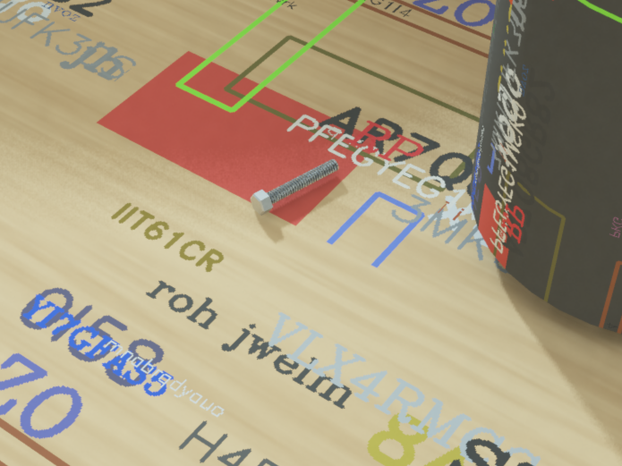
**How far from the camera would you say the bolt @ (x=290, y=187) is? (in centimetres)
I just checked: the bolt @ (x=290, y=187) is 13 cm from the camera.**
13 cm

